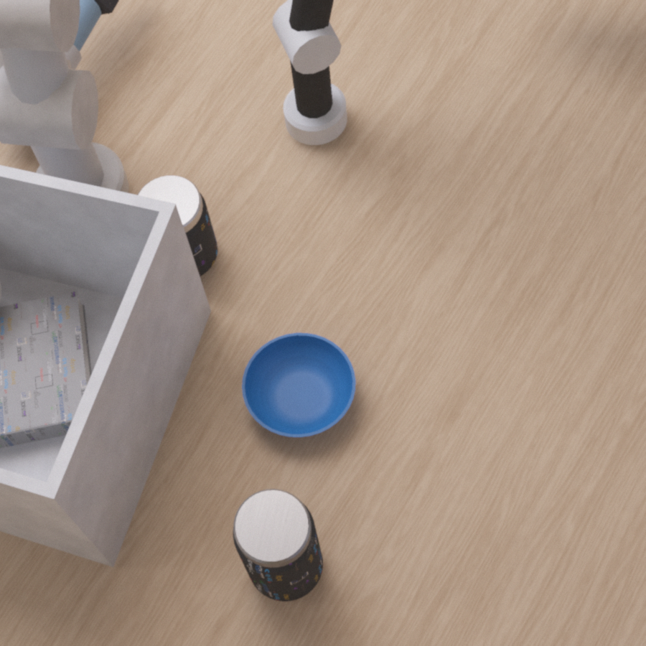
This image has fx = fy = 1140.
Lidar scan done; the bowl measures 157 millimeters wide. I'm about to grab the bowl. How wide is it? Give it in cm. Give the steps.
Real size ≈ 15.7 cm, as given
No estimate is needed, so the answer is 15.7 cm.
